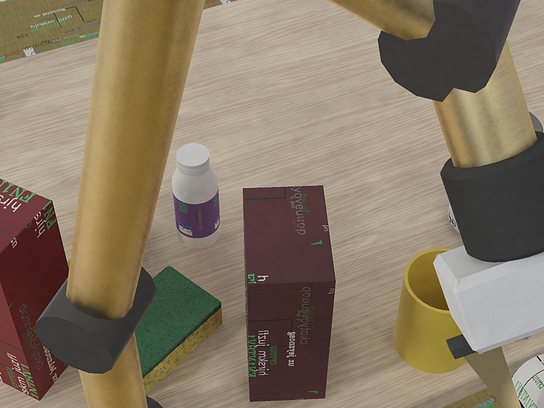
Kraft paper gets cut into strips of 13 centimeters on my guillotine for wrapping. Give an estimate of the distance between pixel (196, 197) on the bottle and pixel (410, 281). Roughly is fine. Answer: It comes to 21 centimeters.
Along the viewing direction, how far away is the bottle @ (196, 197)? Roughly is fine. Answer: Approximately 84 centimeters.
